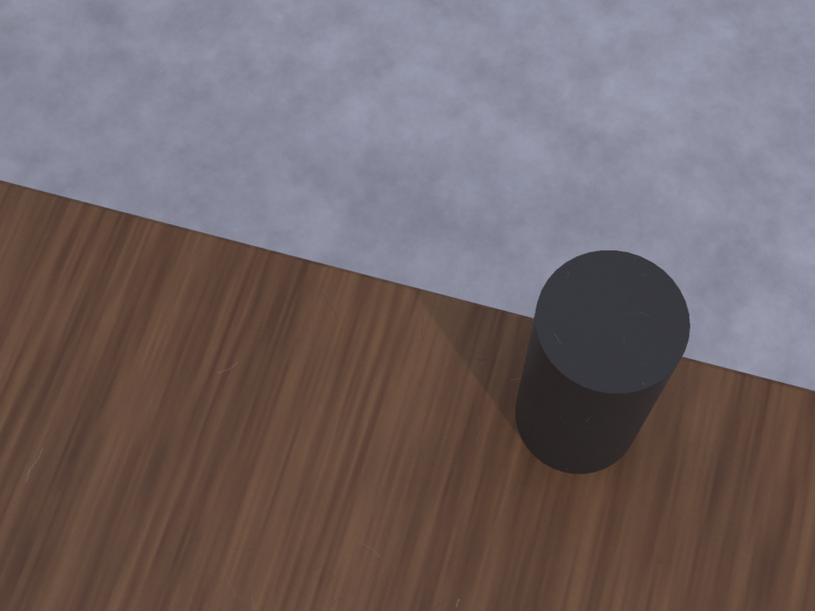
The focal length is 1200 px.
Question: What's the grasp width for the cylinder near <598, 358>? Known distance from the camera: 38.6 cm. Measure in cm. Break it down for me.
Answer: Depth = 38.6 cm (your figure)
Edge pixels: (532, 325), (658, 397)
Size in pixels = √((658 - 532)² + (397 - 325)²) = 145 px
Actual size = depth × size in pixels / focal length = 38.6 × 145 / 1200 = 4.7 cm
